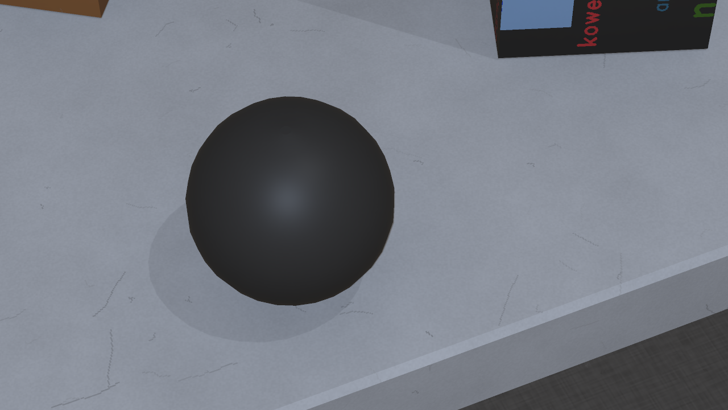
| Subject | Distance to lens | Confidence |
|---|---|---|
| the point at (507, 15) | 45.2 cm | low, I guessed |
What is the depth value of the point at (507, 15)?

It's roughly 49.9 cm from the lens.

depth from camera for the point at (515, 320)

About 45.2 cm from the camera.

